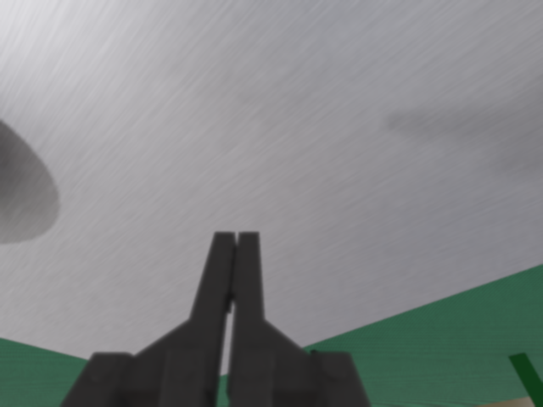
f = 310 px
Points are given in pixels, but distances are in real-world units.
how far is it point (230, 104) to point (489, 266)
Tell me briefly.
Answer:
It comes to 24.1 centimetres.
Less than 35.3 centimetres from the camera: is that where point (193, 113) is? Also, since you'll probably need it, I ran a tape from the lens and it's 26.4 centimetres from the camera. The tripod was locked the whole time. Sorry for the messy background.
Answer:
Yes.
